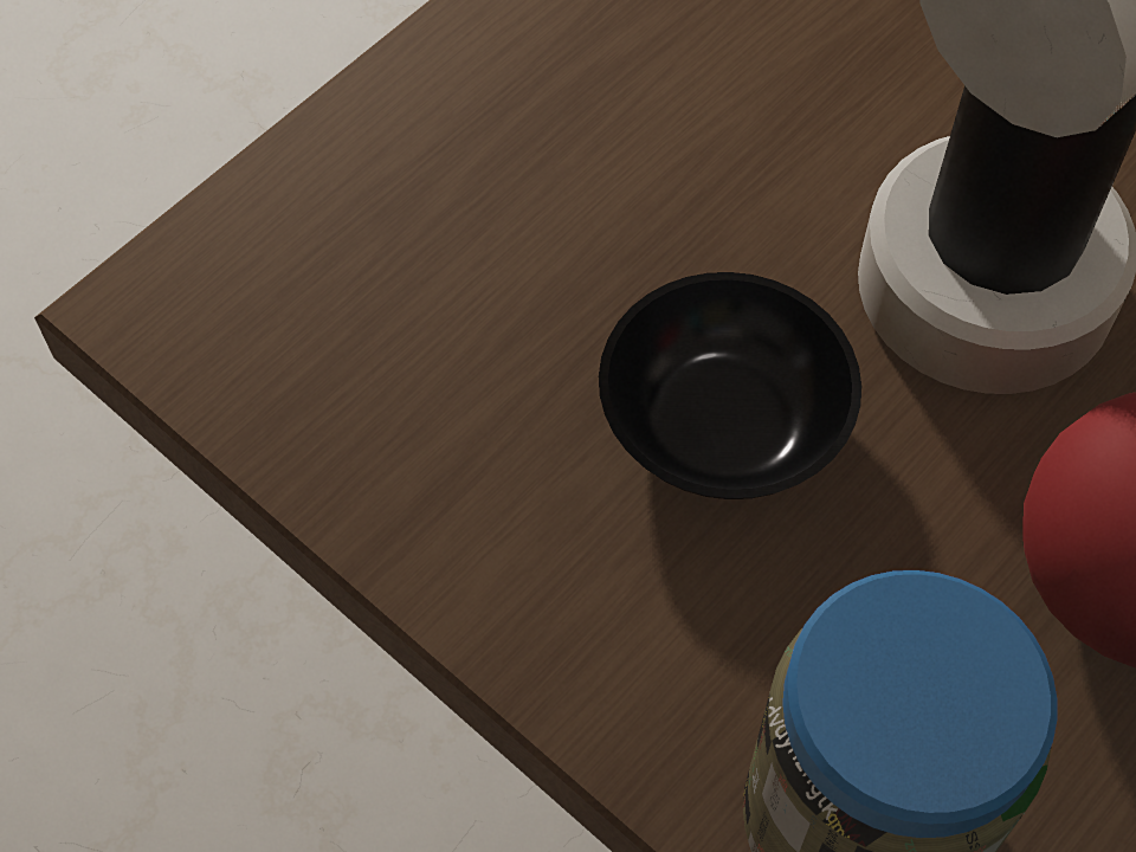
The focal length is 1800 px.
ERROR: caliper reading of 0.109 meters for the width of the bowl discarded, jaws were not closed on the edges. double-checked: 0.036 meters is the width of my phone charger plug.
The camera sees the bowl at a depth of 0.579 meters.
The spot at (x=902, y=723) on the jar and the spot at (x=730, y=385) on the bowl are 0.181 meters apart.
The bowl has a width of 0.081 meters.
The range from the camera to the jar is 0.42 meters.
